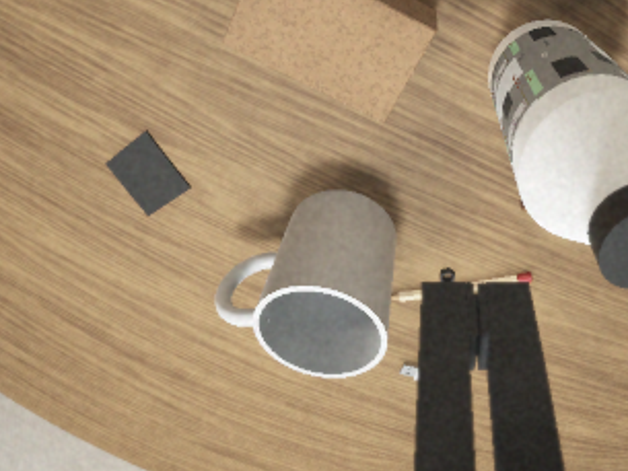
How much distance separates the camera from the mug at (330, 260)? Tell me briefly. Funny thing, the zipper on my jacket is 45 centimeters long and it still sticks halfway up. 25.4 centimeters or so.
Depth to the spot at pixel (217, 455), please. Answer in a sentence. I'd estimate 55.8 centimeters.
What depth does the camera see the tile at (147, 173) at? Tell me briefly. Somewhere near 32.9 centimeters.
